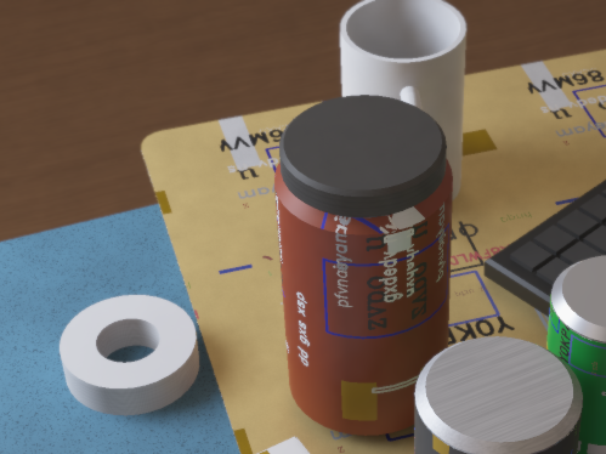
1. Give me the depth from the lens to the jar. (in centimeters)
Close to 66.4 centimetres.
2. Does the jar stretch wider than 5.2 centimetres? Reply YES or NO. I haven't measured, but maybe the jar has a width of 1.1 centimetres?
YES
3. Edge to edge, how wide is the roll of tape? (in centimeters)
6.6 centimetres wide.
